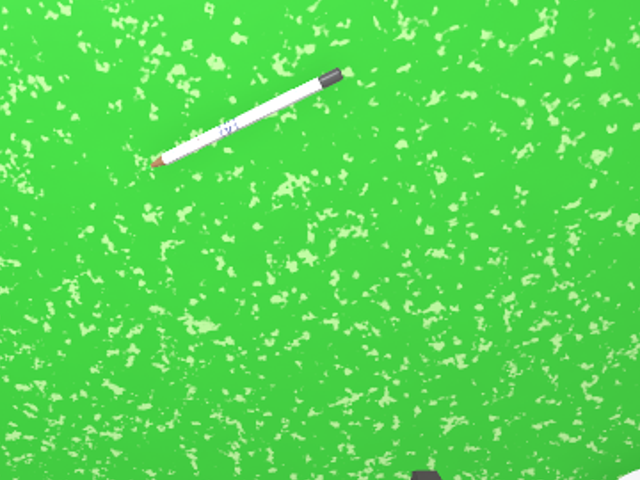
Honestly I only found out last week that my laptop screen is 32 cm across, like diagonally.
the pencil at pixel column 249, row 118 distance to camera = 35.3 cm
